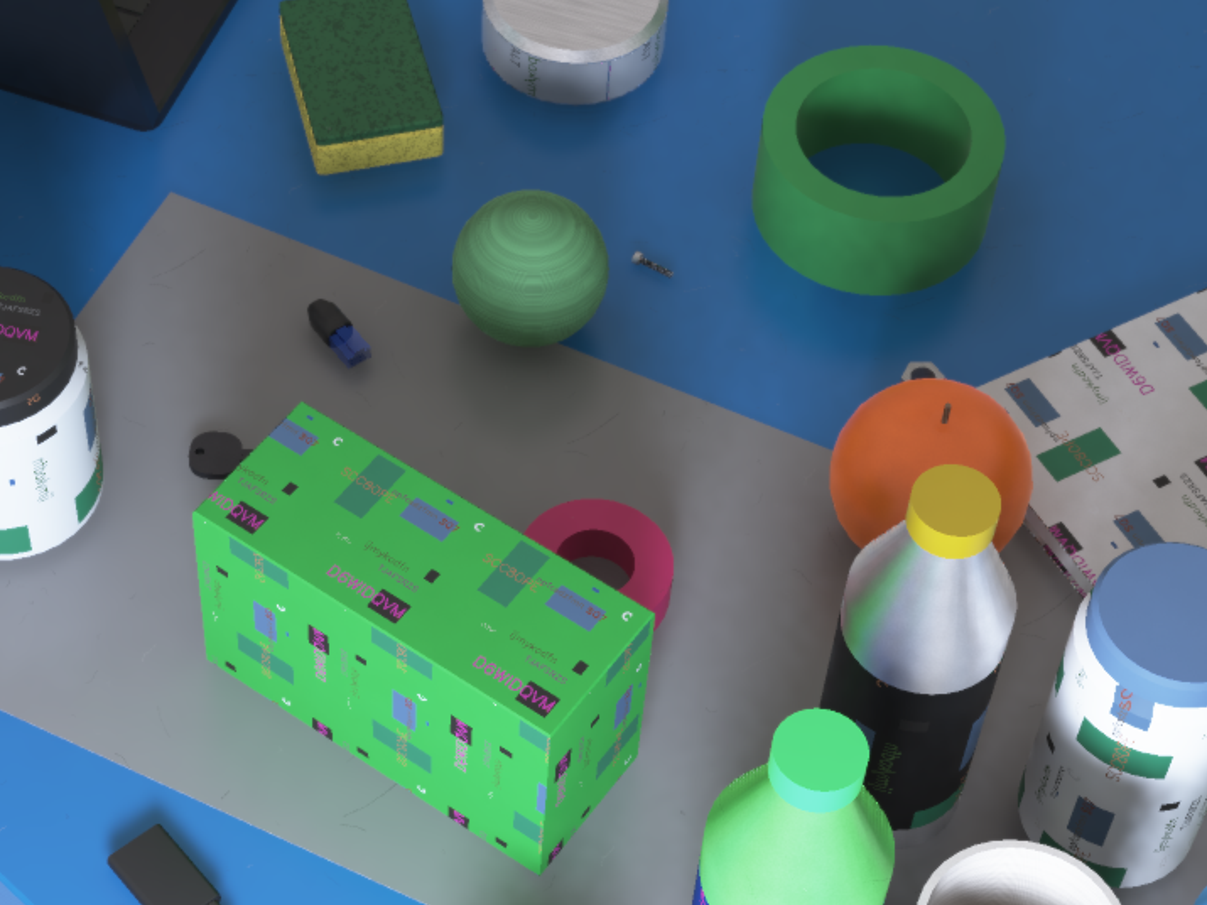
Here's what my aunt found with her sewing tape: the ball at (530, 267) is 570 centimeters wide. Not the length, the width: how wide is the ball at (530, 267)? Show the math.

570 centimeters can't be right, so I'll go by the picture.
Distance from the camera ~ 120.8 cm
Opposite edges: (475, 323), (585, 213)
Span in the image = sqrt((585 - 475)**2 + (323 - 213)**2) = 156 px
Focal length ~ 2890 px
Real span = distance from the camera * span in the image / focal length = 120.8 * 156 / 2890 = 6.5 cm
